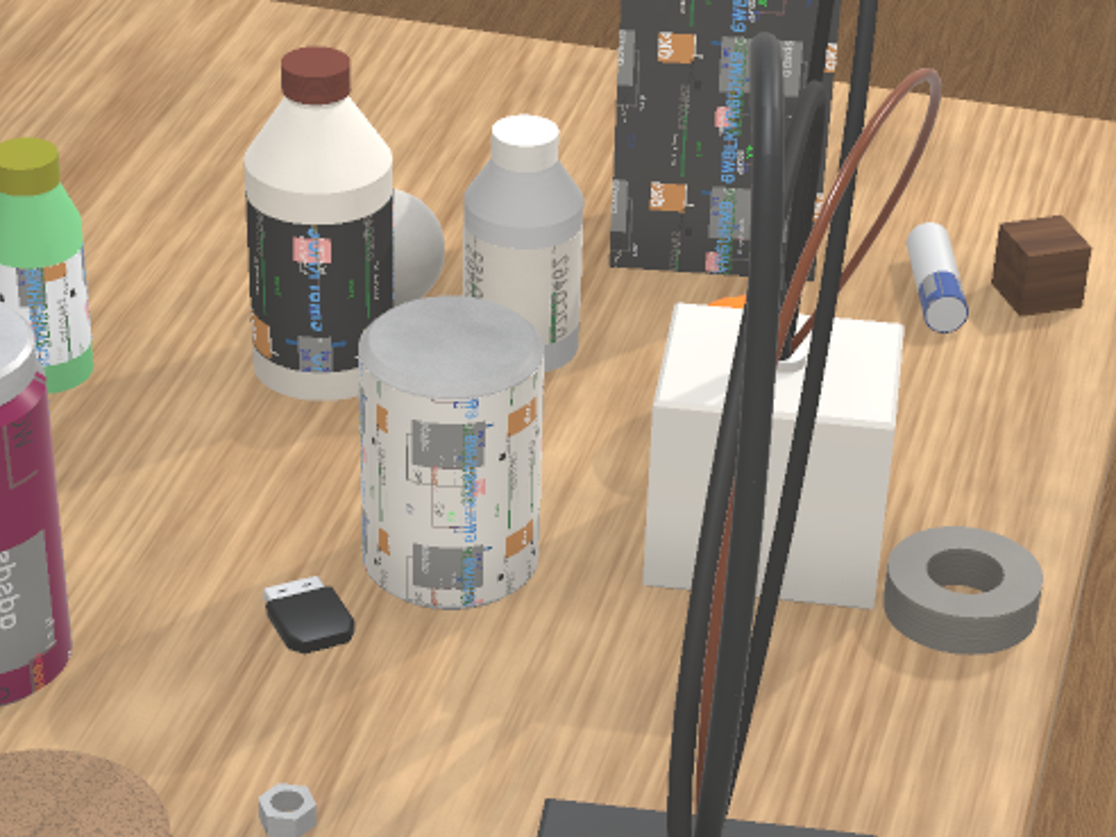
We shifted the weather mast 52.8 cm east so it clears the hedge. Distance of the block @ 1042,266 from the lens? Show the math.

Real size ≈ 4.6 cm
Endpoints: (995, 272), (1089, 258)
Apparent size = √((1089 − 995)² + (272 − 258)²) = 95 px
Focal length ≈ 2840 px
Distance from the camera = focal length × real size ÷ apparent size = 2840 × 4.6 ÷ 95 = 137.5 cm
